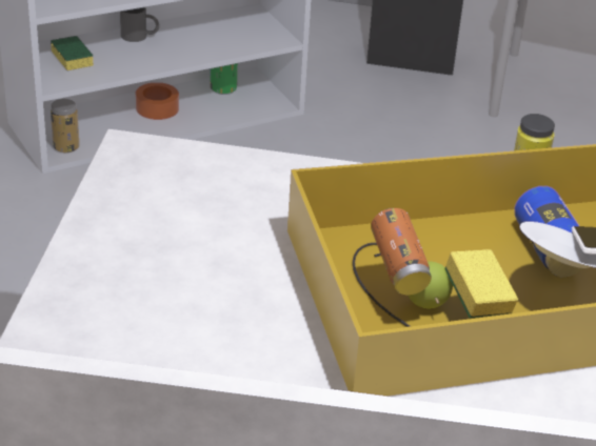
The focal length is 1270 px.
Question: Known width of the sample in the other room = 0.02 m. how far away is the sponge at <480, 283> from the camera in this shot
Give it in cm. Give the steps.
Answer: Real span ≈ 7.7 cm
Edge pixels: (458, 294), (503, 272)
Apparent span = sqrt((503 - 458)^2 + (294 - 272)^2) = 50 px
Distance = focal length * real span / apparent span = 1270 * 7.7 / 50 = 195.6 cm
